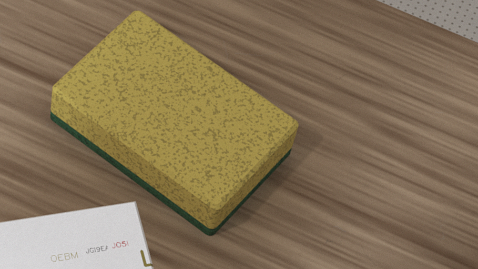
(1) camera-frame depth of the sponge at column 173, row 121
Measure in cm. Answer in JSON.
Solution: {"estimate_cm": 85}
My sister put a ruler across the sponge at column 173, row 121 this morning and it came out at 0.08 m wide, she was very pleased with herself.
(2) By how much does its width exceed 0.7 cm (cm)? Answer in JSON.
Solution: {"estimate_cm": 7.3}
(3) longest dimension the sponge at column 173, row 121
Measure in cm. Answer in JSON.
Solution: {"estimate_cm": 12}
